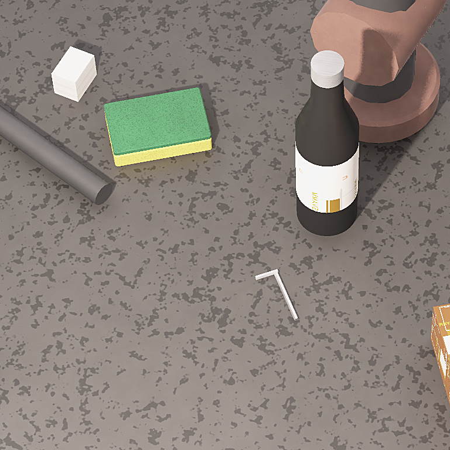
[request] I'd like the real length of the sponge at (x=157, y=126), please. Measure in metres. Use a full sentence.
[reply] The span of the sponge at (x=157, y=126) along its longest direction is 0.1 m.
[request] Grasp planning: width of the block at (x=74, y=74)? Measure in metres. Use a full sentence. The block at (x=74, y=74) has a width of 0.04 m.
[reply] The width across the block at (x=74, y=74) works out to 0.04 m.
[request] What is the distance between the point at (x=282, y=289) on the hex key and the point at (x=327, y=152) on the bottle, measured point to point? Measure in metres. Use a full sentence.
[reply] Going straight from the point at (x=282, y=289) on the hex key to the point at (x=327, y=152) on the bottle covers 0.15 m.
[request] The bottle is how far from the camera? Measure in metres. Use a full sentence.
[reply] Measured from the camera, the bottle is 1.95 m away.
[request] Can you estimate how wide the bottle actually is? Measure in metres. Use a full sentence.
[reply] In reality, the bottle is 0.06 m wide.
